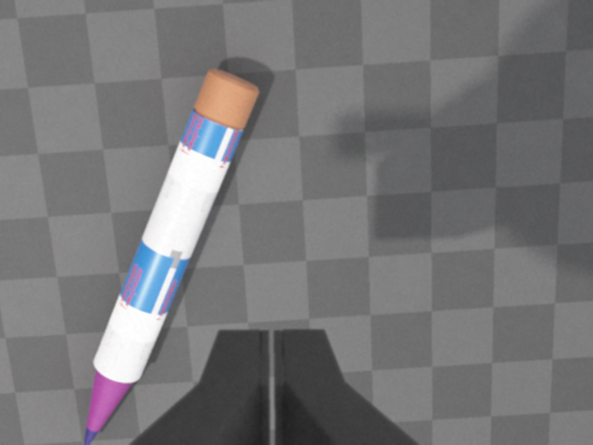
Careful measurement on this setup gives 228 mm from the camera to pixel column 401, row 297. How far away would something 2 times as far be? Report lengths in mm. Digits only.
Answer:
456
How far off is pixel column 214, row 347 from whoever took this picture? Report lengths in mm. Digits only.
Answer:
135
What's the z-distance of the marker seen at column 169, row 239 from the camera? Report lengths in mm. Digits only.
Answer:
204
